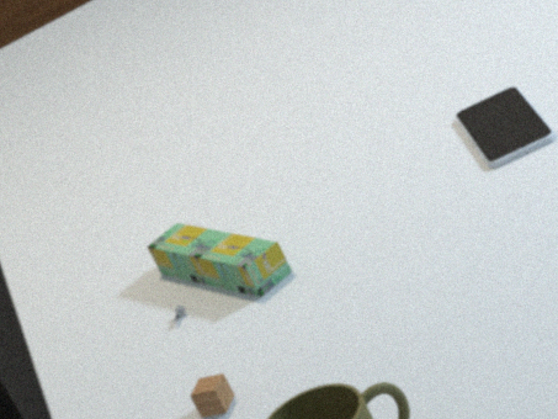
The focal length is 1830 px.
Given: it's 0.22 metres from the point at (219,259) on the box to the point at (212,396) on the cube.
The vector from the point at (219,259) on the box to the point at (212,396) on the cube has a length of 0.22 metres.
